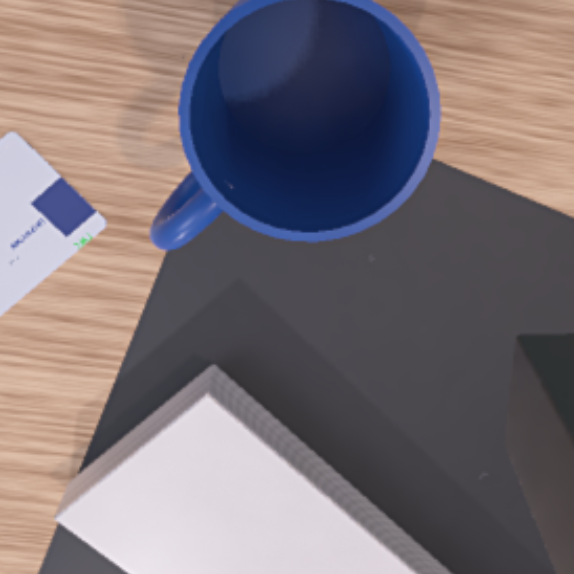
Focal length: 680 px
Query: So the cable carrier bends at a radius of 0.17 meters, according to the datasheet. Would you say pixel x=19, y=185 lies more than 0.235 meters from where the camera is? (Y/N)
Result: Y.
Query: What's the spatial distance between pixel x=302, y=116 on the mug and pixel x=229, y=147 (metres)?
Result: About 0.046 meters apart.
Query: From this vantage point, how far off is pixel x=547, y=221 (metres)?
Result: Roughly 0.286 meters from the viewpoint.
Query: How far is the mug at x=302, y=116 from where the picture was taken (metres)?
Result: It's about 0.261 meters away.
